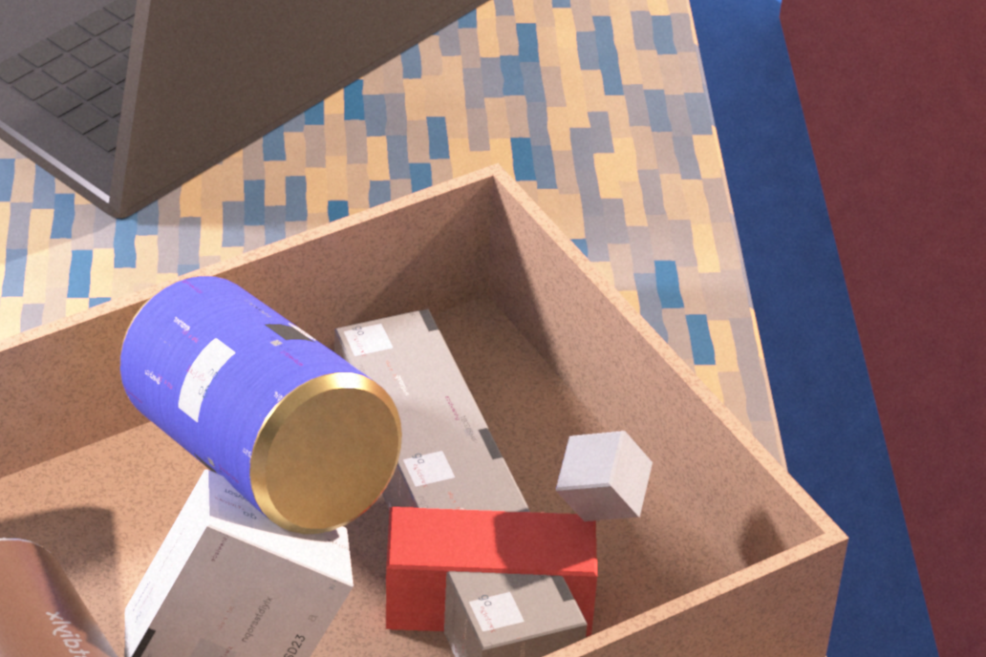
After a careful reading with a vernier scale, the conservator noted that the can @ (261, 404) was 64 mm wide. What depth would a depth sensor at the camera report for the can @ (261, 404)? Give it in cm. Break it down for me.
Real size ≈ 6.4 cm, as given
Endpoints: (210, 469), (309, 336)
Size in the image = √((309 - 210)² + (469 - 336)²) = 166 px
Focal length ≈ 2630 px
Depth = focal length · real size / size in the image = 2630 · 6.4 / 166 = 101.4 cm
